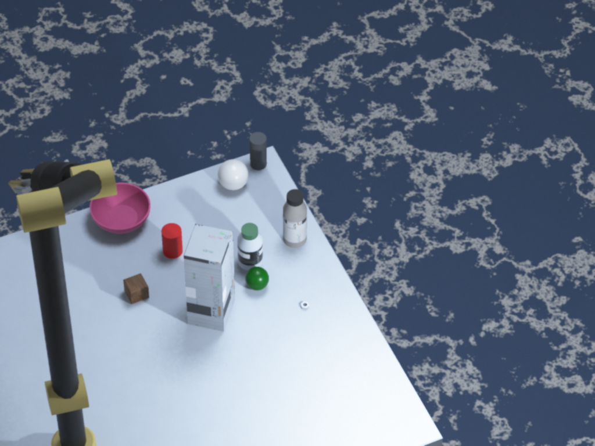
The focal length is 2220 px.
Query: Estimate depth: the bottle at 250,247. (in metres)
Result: 3.93
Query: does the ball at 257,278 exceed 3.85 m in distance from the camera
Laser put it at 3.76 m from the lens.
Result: no
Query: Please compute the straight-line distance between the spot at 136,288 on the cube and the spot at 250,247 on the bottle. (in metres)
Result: 0.21
